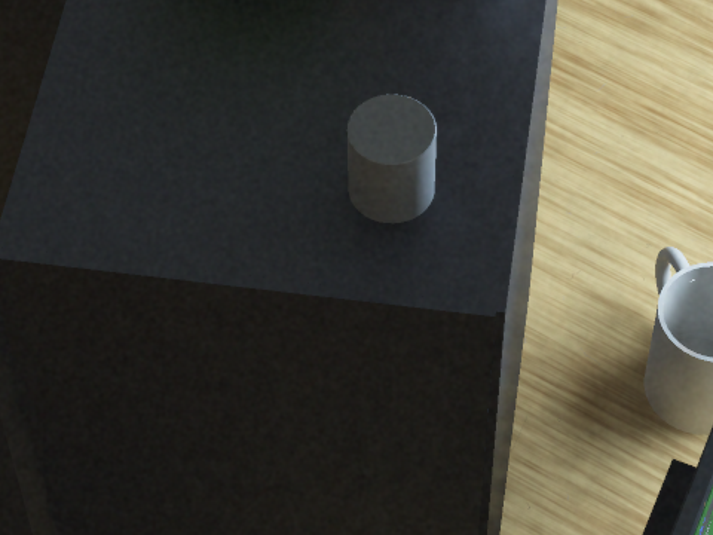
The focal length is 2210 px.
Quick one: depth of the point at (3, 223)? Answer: around 83.3 centimeters
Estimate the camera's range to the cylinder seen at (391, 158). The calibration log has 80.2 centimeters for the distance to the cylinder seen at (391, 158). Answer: 80.2 centimeters
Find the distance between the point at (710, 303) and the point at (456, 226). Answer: around 62.6 centimeters
